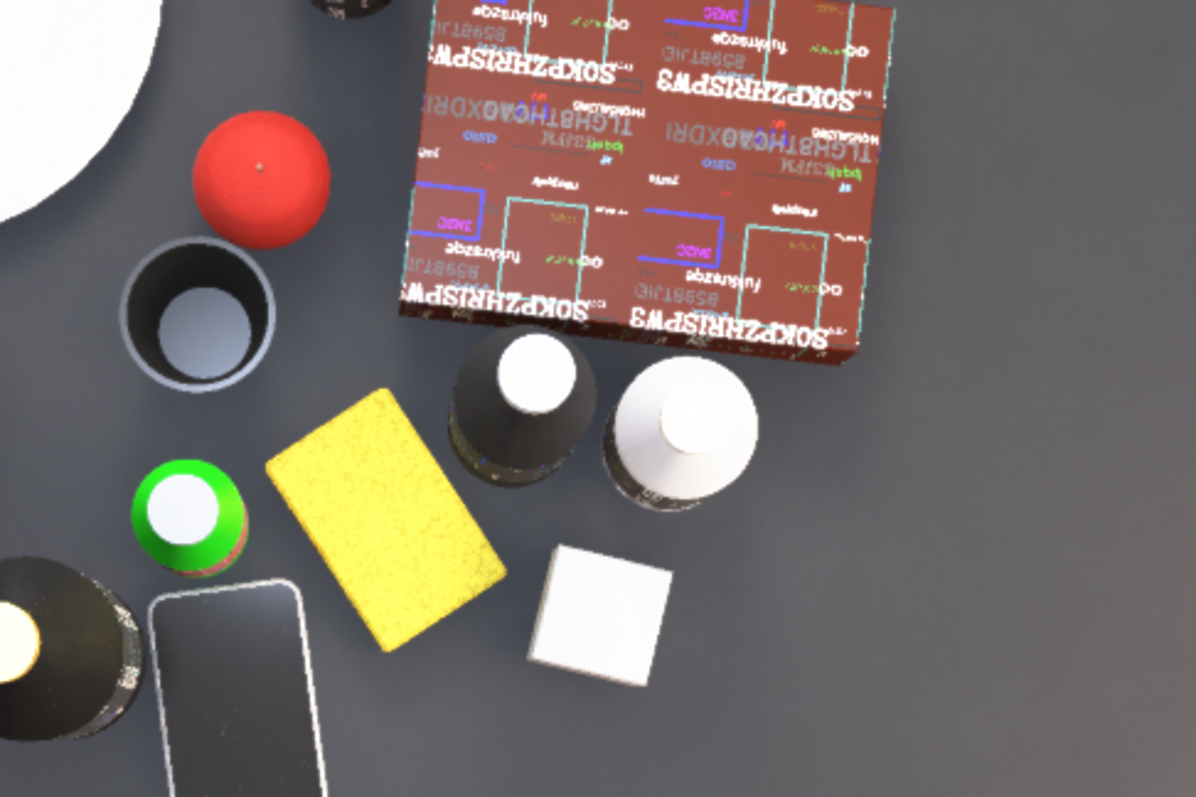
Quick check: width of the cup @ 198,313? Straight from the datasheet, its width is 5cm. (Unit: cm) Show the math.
True size = 5.0 cm (your figure)
Answer: 5.0 cm
